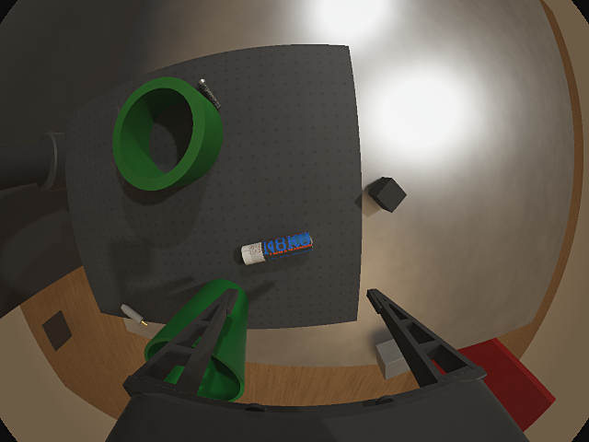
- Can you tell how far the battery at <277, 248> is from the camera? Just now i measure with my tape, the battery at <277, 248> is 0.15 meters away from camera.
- 0.15 meters.
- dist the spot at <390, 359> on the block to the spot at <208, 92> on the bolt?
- 0.275 meters.
